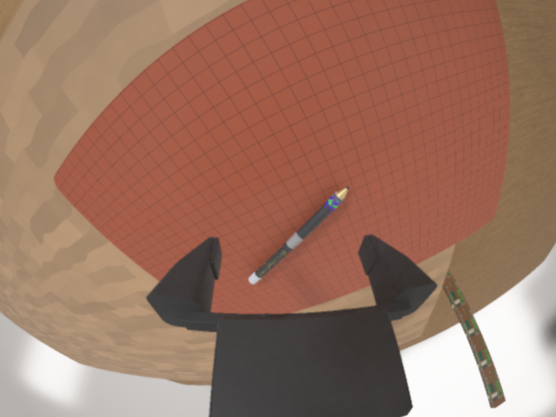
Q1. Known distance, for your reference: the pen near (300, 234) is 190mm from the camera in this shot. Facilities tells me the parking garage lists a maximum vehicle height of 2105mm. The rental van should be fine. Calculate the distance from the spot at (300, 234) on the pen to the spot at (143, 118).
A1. 150mm.

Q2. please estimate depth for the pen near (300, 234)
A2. 190mm.

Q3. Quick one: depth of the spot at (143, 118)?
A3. 125mm.

